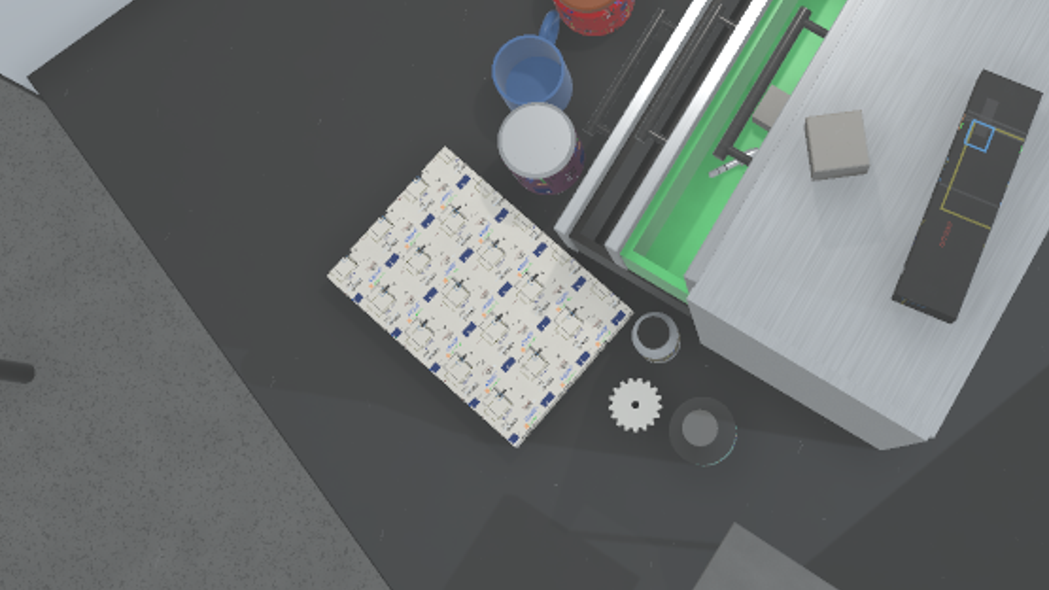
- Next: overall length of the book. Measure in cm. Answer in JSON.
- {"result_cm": 25}
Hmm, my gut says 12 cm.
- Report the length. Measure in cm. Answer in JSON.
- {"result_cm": 25}
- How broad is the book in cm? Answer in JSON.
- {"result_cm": 17}
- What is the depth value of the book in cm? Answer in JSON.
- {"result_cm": 178}
